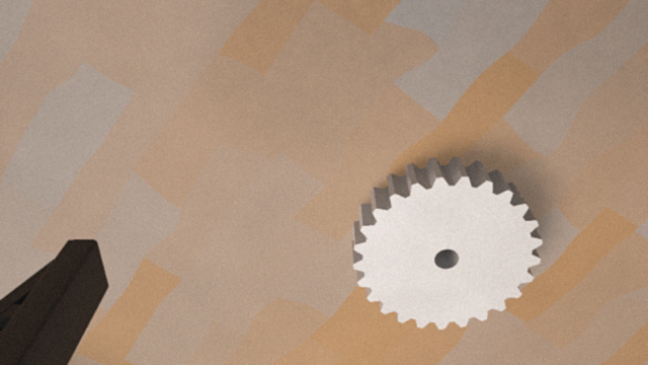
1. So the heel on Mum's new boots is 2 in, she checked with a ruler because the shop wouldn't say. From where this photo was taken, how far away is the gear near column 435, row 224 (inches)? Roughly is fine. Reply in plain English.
Looks like 5 in.
